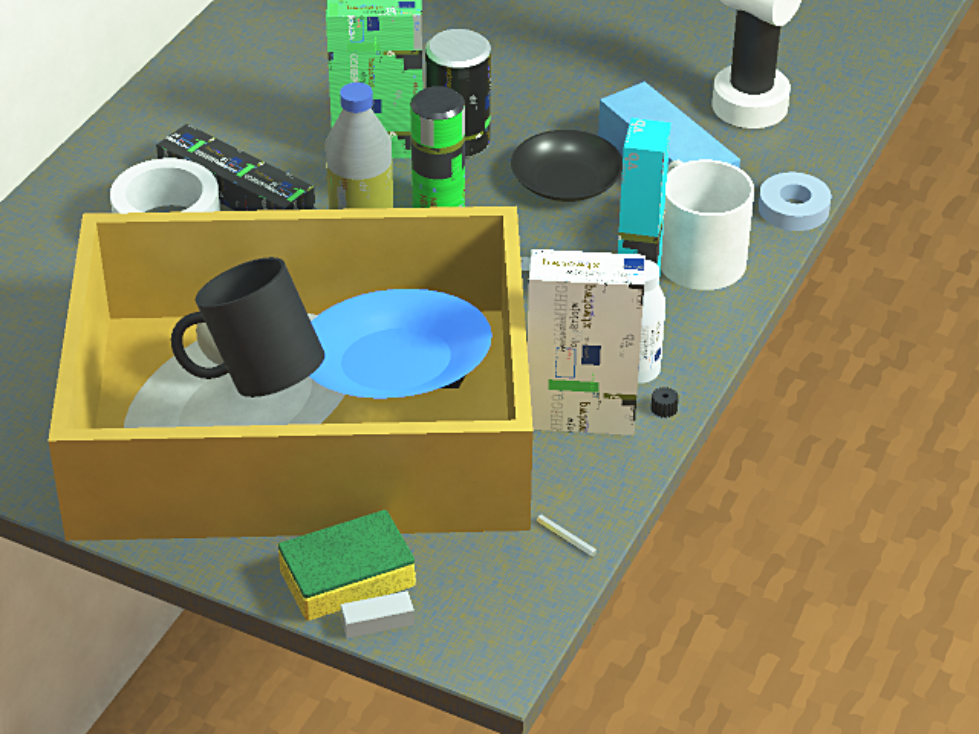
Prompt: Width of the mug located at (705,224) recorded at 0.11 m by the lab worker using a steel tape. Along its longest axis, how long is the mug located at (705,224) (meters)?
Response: 0.17

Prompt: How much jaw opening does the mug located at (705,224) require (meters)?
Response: 0.11

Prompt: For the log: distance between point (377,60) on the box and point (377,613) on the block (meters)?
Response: 0.89

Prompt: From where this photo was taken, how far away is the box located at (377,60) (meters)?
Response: 3.13

